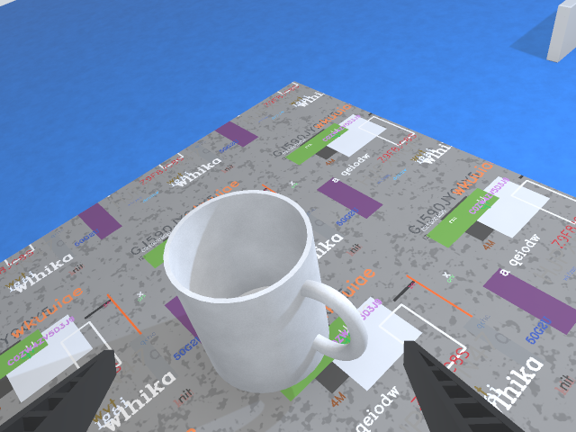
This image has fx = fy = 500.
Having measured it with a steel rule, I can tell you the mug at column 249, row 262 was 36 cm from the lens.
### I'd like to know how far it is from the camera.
36 cm

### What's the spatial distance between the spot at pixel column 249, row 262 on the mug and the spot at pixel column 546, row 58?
around 234 cm

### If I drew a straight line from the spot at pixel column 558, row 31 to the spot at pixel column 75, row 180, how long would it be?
around 215 cm

